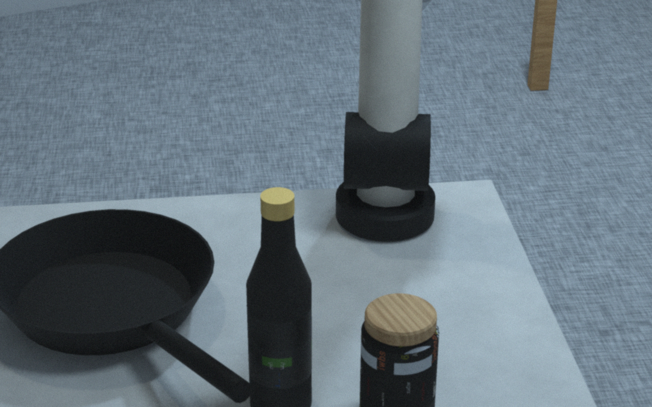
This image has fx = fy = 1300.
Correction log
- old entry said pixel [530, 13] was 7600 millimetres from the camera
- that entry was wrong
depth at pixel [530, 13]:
4164 millimetres
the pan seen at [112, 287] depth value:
1418 millimetres
